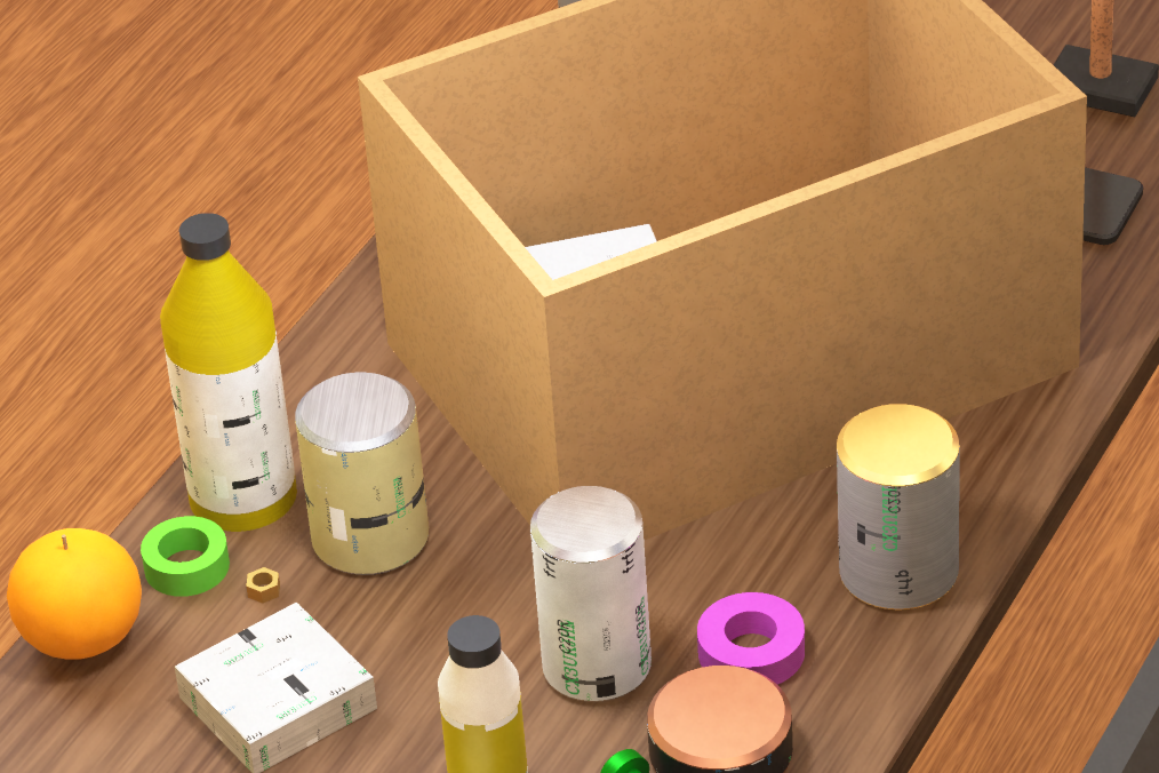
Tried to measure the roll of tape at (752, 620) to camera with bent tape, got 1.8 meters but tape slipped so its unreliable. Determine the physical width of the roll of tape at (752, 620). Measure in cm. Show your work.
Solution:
Distance from the camera ≈ 239.6 cm
Edges: (699, 622), (804, 645)
Span in pixels = sqrt((804 - 699)^2 + (645 - 622)^2) = 107 px
Focal length ≈ 3970 px
Physical span = distance from the camera * span in pixels / focal length = 239.6 * 107 / 3970 = 6.5 cm
